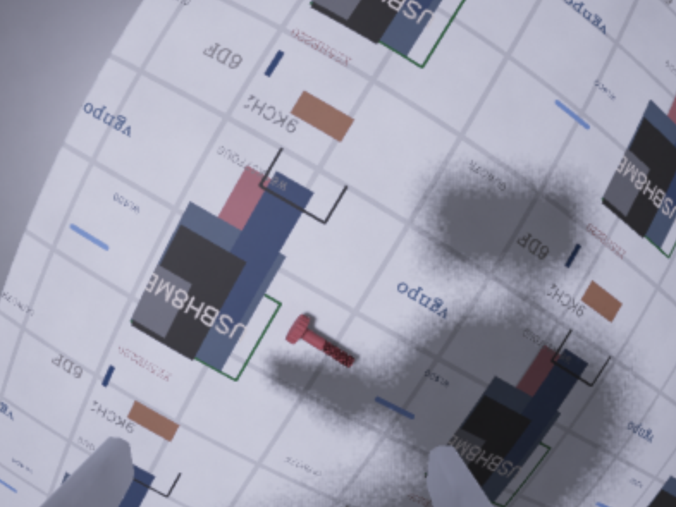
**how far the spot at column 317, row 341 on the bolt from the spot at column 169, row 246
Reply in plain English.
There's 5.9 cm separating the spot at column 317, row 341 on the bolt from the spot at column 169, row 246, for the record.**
5.9 cm

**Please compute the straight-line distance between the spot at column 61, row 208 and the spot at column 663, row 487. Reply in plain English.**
Straight line: 29.4 cm.

